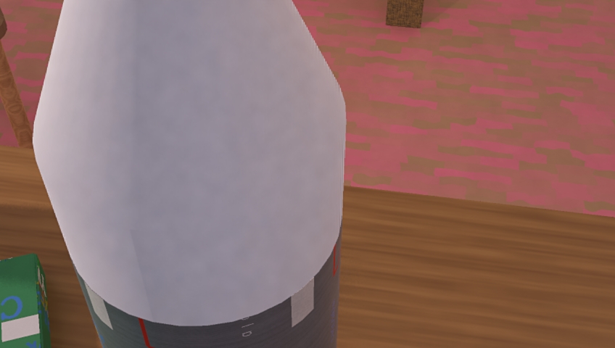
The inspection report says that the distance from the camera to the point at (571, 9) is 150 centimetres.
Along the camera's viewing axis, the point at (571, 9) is 150 centimetres out.
